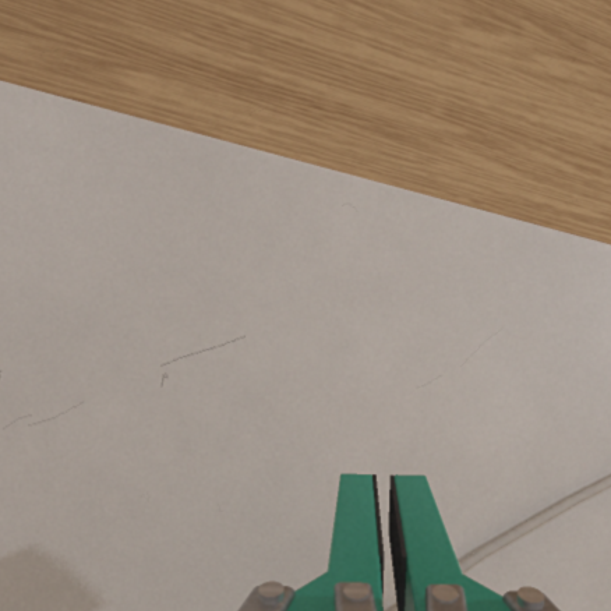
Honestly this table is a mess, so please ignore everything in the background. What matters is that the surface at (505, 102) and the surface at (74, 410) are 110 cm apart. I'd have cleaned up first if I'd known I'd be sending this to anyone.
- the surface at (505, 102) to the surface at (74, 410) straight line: 110 cm.
